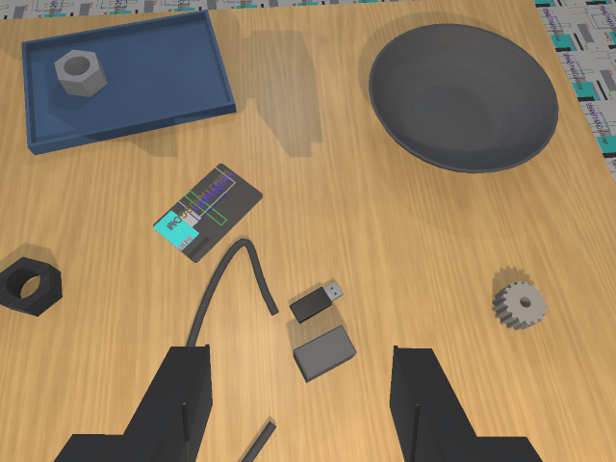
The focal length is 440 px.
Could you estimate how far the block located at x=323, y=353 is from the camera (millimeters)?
314 millimeters
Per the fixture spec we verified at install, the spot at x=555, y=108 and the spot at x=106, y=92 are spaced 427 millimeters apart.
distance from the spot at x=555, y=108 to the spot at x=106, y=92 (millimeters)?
427 millimeters
